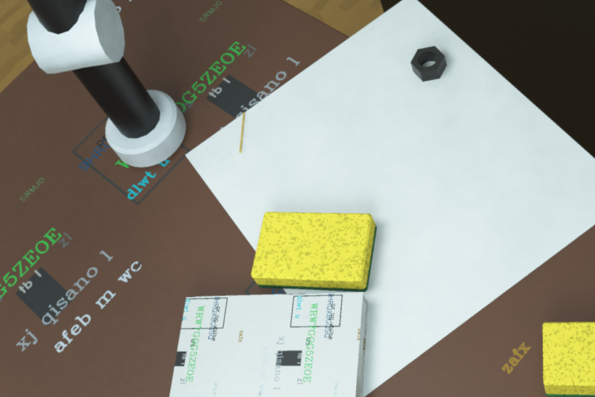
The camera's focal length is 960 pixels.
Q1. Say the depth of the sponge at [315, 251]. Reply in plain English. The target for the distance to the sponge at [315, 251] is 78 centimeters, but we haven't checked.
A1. Somewhere near 93.1 centimeters.

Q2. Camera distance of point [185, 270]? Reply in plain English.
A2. Somewhere near 99.6 centimeters.

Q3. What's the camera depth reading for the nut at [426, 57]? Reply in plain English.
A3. Close to 103.6 centimeters.

